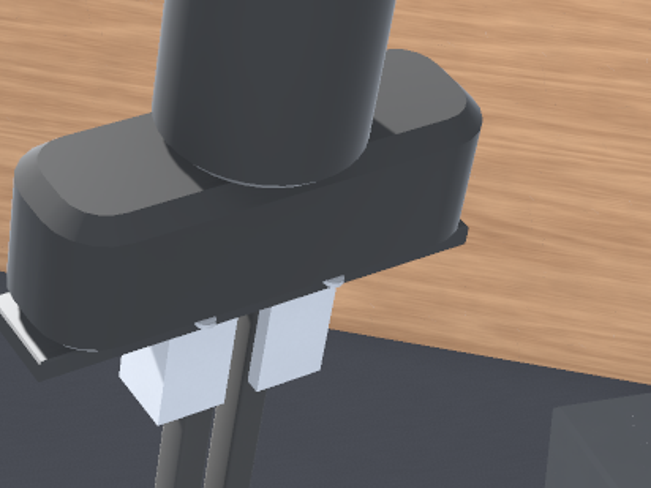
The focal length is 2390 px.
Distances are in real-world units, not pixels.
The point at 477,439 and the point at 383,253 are 98.9 inches apart.
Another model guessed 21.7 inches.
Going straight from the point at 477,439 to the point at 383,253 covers 98.9 inches.
